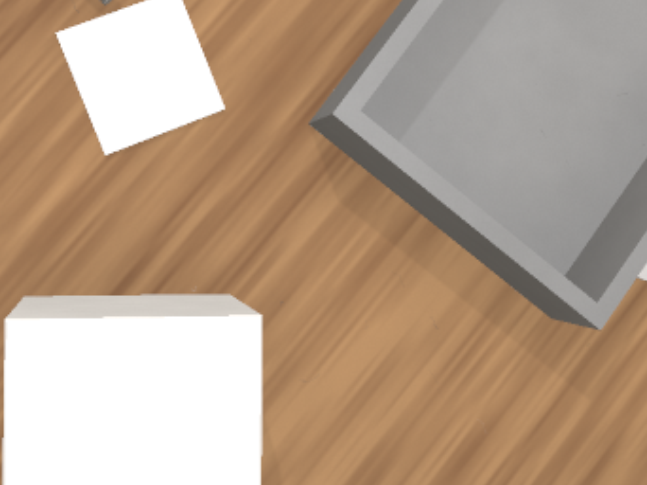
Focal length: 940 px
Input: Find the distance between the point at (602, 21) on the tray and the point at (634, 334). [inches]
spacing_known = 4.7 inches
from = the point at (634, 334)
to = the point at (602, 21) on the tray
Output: 4.7 inches
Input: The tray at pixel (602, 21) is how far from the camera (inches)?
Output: 14.1 inches
